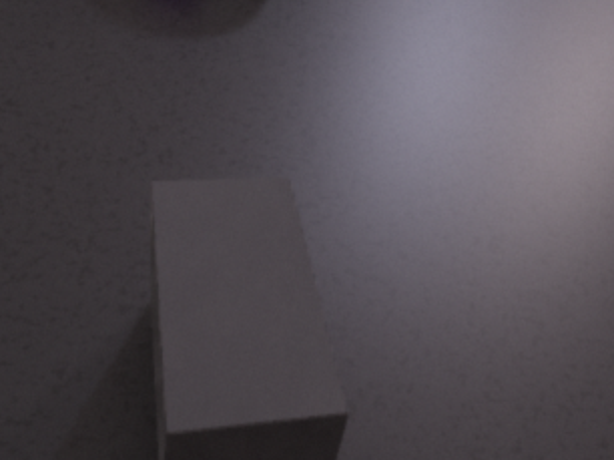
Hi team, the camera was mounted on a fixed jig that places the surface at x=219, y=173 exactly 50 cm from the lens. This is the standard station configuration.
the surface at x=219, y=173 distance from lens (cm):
50
